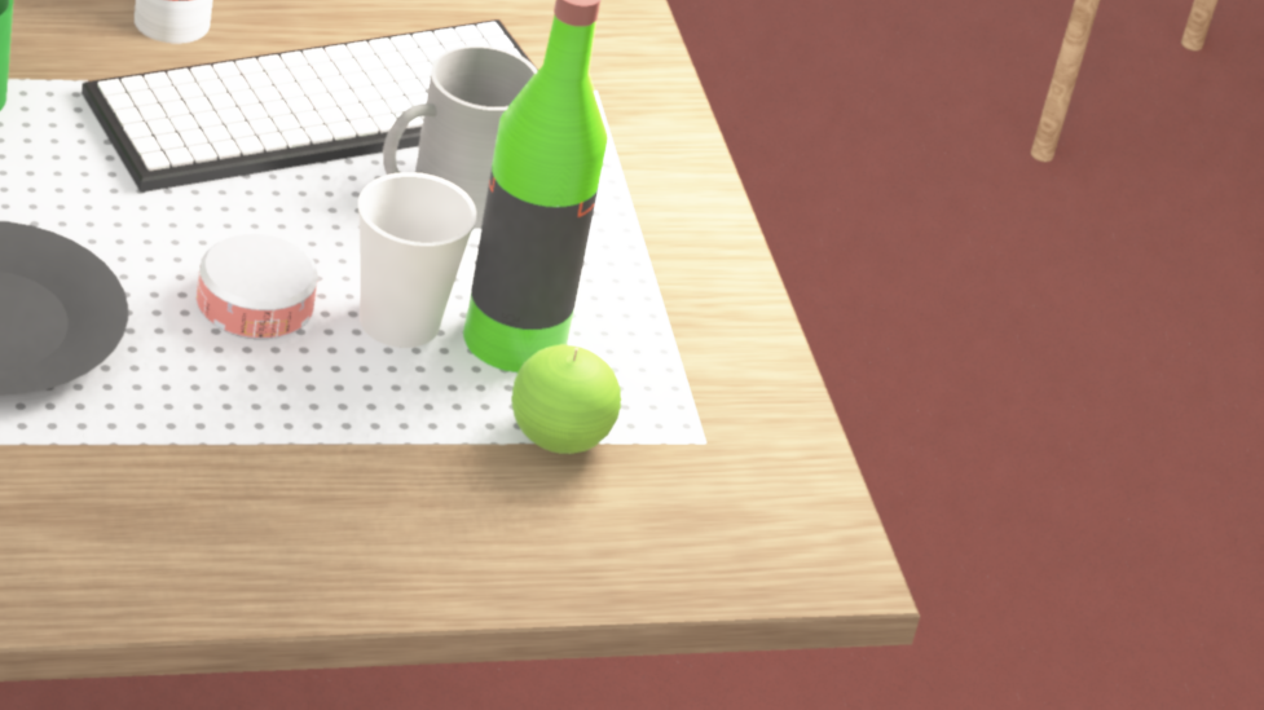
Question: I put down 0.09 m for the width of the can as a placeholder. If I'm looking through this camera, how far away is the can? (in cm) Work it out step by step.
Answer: Actual span: about 8.3 cm
Edges: (199, 280), (316, 293)
Span in pixels = sqrt((316 - 199)^2 + (293 - 280)^2) = 118 px
Focal length: about 3400 px
Depth = focal length * actual span / span in pixels = 3400 * 8.3 / 118 = 239.2 cm
